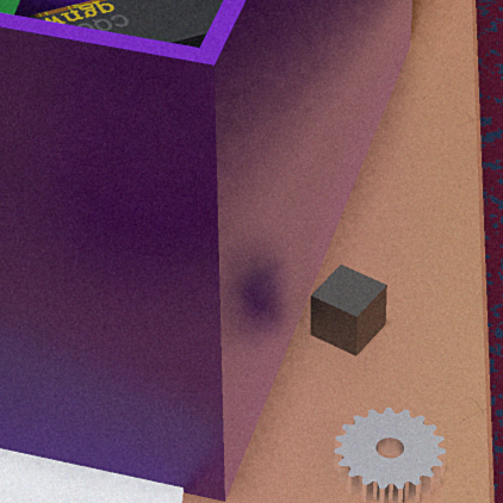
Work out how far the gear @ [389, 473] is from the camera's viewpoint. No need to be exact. 105 cm
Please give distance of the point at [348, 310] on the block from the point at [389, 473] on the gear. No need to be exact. 8 cm
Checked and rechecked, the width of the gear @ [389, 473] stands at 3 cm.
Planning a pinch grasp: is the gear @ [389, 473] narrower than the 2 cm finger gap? Nope
